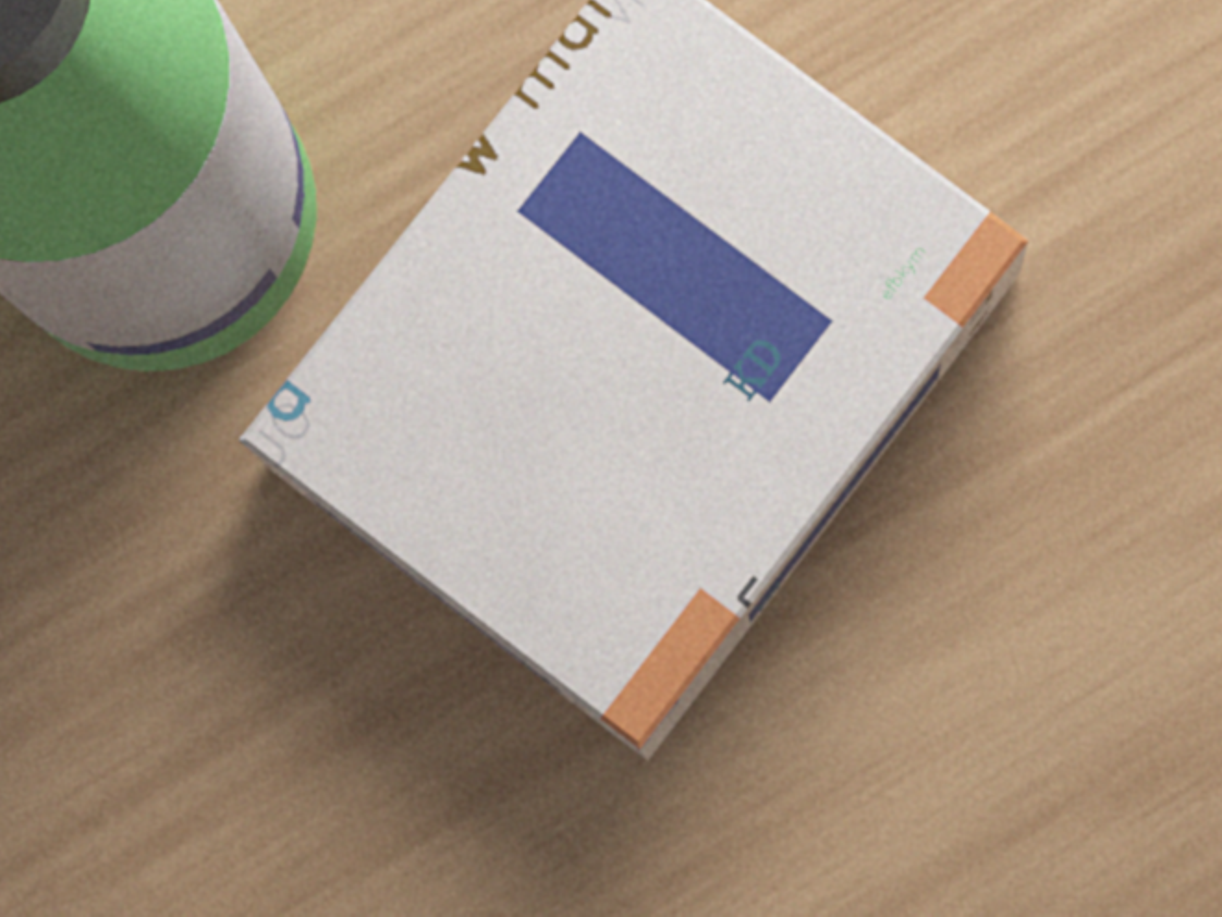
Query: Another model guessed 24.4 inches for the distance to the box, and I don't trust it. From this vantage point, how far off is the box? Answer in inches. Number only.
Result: 21.8
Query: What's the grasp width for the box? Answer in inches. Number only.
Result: 2.9
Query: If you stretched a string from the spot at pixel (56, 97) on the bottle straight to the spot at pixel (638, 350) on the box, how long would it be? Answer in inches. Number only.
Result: 4.7
